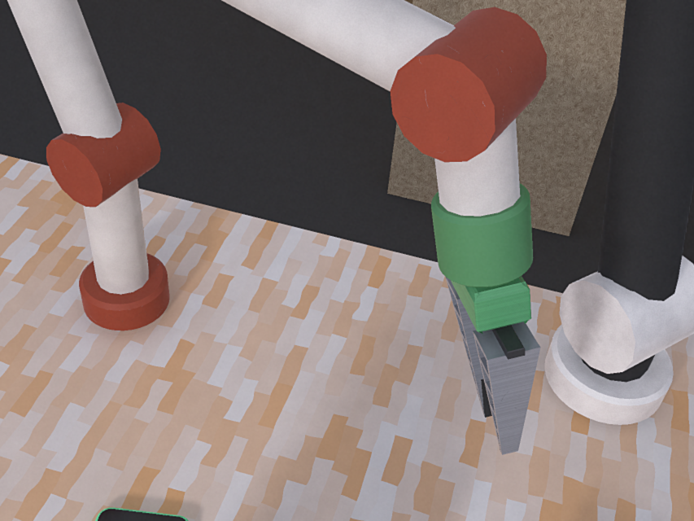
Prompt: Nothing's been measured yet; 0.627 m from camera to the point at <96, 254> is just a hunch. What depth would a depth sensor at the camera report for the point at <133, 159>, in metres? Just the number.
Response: 0.672

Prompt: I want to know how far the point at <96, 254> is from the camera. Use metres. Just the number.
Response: 0.736

